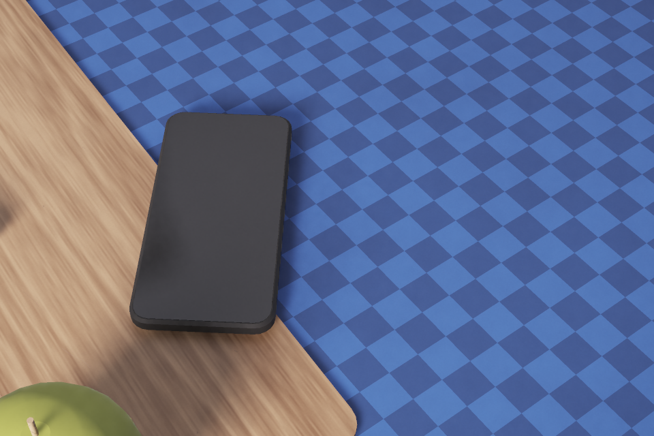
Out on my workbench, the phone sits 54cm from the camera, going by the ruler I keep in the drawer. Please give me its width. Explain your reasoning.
Distance = 54.0 cm (as stated)
Edges: (147, 217), (282, 229)
Size in the image = √((282 − 147)² + (229 − 217)²) = 136 px
Focal length ≈ 1070 px
Actual size = distance × size in the image / focal length = 54.0 × 136 / 1070 = 6.9 cm
